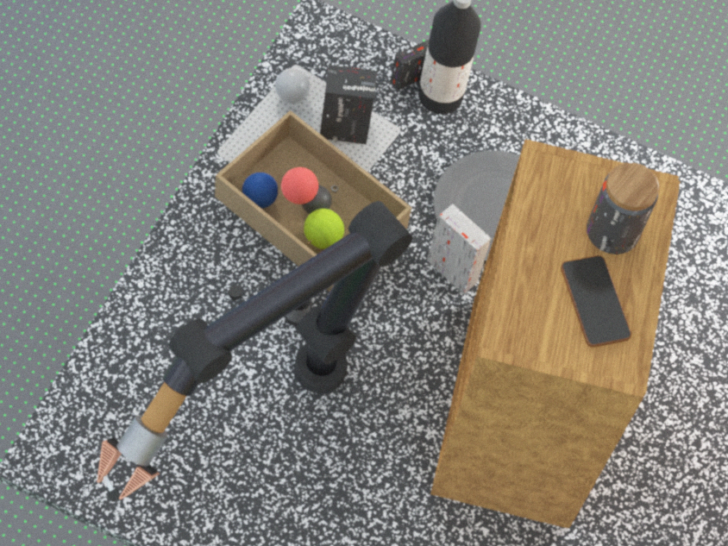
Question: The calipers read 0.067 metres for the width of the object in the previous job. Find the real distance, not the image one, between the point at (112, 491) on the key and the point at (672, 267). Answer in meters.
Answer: 1.13 metres

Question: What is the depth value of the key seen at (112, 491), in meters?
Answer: 2.77 metres

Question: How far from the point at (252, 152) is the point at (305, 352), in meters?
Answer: 0.41 metres

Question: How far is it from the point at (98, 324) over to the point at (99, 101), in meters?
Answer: 1.42 metres

